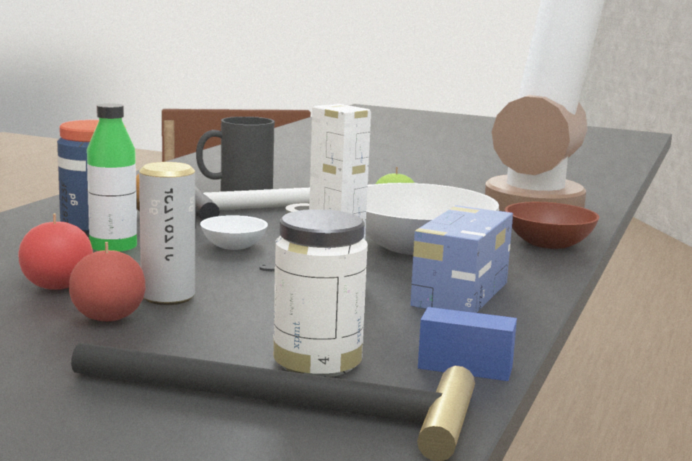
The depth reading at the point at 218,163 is 164.4 cm.
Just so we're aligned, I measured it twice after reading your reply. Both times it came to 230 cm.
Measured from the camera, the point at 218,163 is 230 cm away.
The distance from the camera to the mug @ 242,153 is 195.9 cm.
